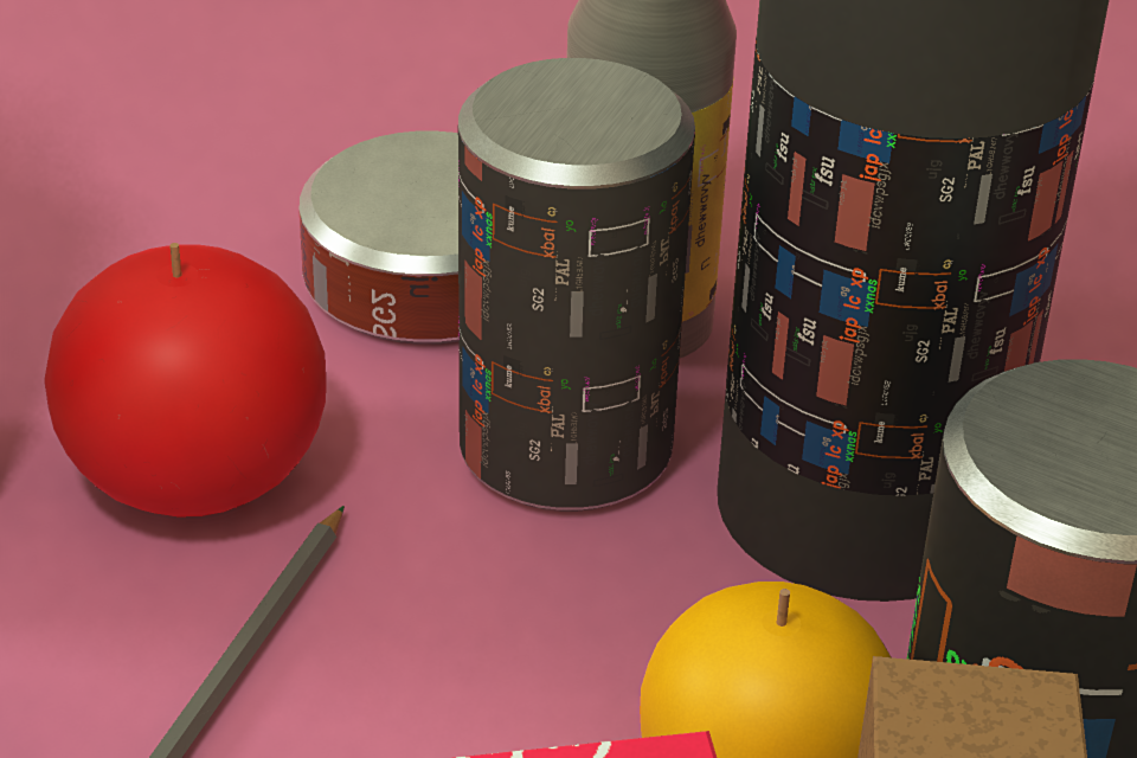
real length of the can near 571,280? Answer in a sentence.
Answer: The span of the can near 571,280 along its longest direction is 133 mm.
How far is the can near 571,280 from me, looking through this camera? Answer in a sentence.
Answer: The camera depth at the can near 571,280 is 620 mm.
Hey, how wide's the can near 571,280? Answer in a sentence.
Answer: Width-wise, the can near 571,280 comes in at 64 mm.
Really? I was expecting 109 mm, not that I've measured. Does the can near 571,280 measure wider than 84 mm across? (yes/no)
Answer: no
